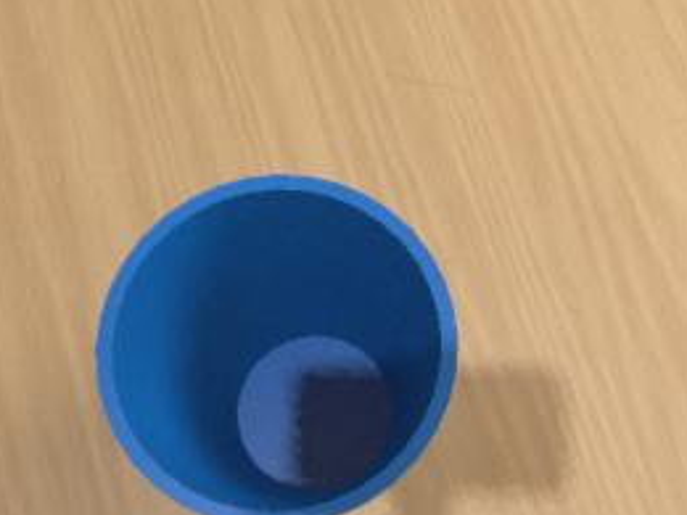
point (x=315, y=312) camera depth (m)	0.234
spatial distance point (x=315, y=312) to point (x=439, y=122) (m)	0.072
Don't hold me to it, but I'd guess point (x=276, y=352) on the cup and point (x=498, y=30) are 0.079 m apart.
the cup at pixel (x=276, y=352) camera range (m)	0.248
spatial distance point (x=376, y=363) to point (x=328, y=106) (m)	0.078
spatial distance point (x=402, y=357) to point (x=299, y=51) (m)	0.109
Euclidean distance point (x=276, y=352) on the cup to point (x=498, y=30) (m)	0.114
